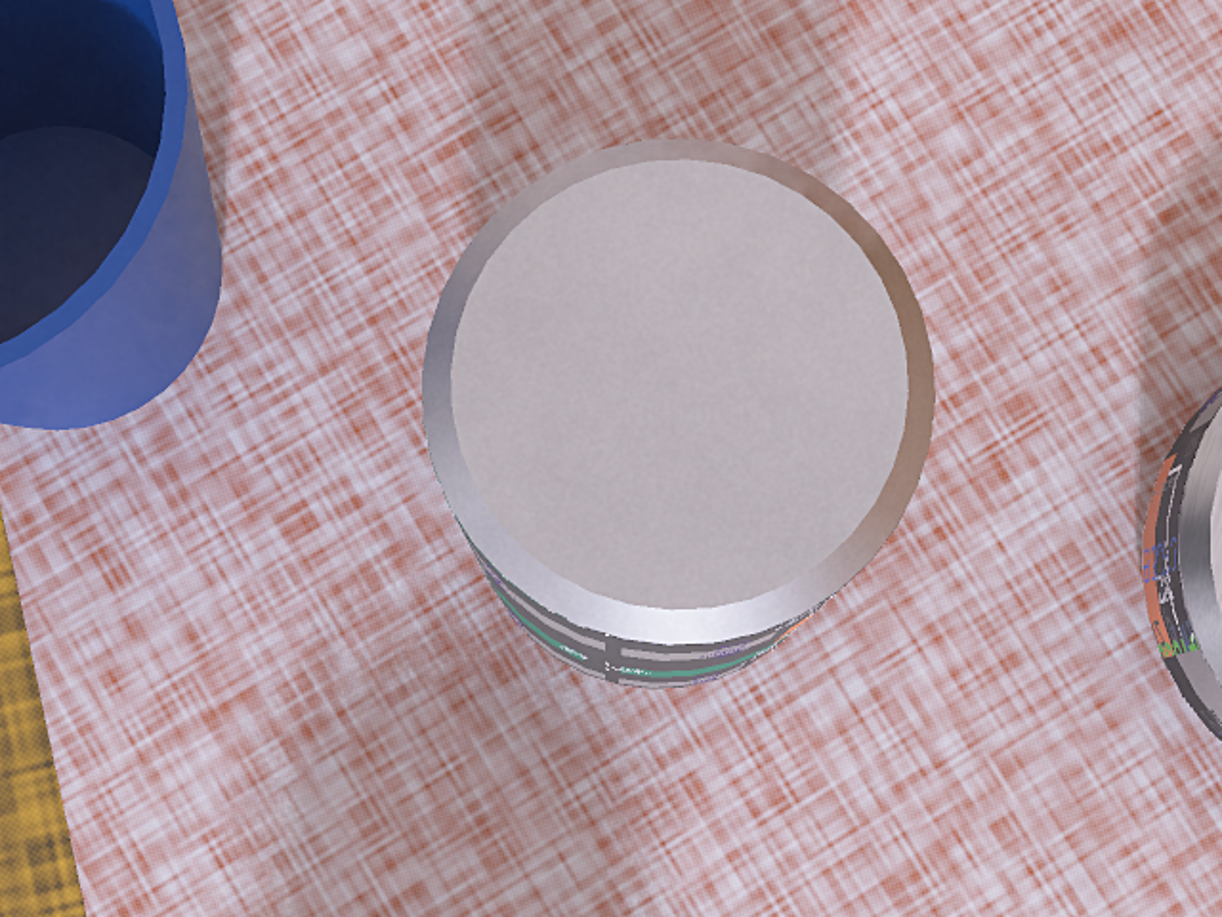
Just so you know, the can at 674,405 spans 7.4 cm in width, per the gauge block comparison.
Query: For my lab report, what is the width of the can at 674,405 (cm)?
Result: 7.4 cm
